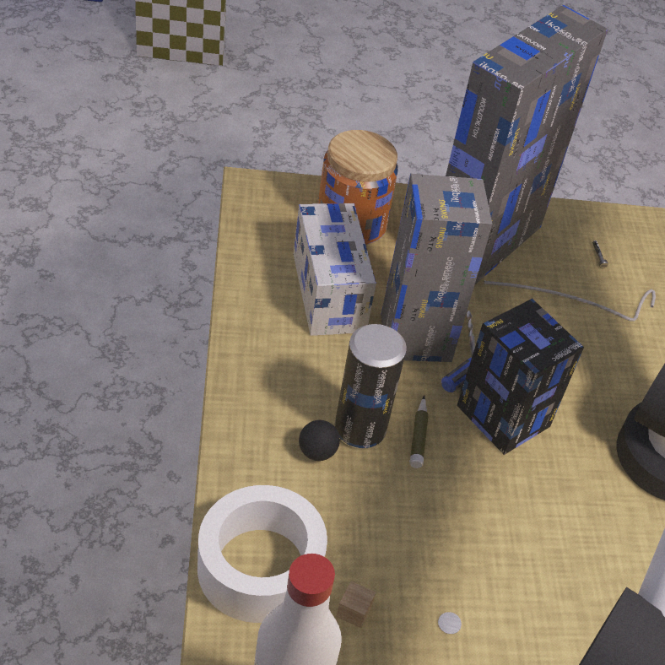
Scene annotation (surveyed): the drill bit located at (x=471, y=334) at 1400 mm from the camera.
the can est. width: 61 mm
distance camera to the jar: 1388 mm
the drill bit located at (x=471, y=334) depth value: 1400 mm
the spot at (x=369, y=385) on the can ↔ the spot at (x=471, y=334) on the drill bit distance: 276 mm
